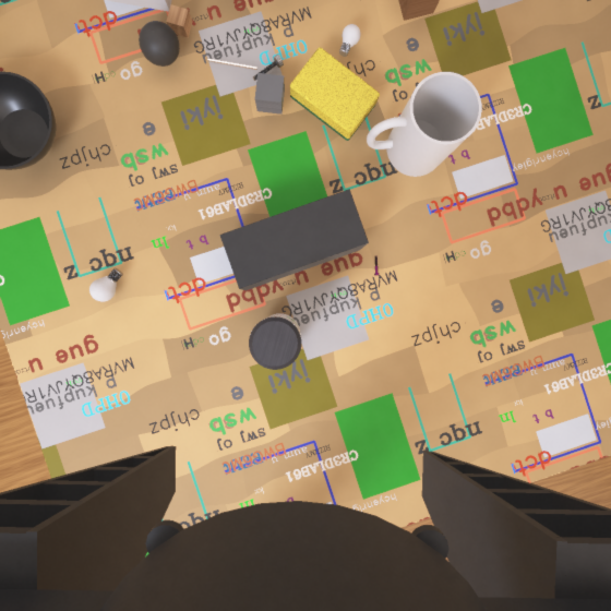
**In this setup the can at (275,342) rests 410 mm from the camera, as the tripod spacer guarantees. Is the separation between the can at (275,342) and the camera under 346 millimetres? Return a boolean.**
False

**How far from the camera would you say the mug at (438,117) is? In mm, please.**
~519 millimetres

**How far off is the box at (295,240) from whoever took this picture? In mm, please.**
~474 millimetres

